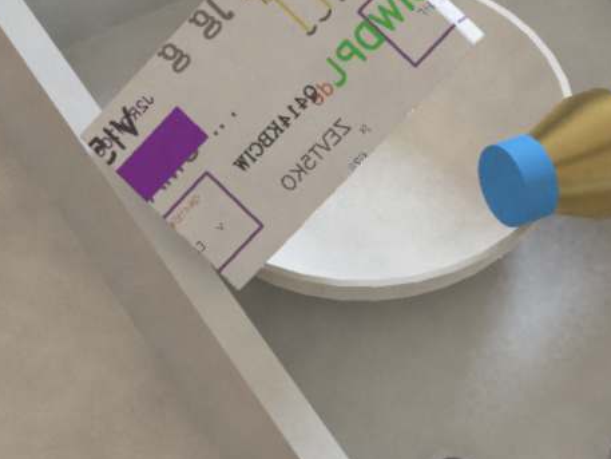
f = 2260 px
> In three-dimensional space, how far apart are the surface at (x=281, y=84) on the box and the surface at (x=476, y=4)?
164 mm
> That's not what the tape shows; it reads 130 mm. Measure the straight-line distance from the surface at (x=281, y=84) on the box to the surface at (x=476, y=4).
130 mm
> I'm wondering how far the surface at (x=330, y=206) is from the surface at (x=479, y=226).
46 mm
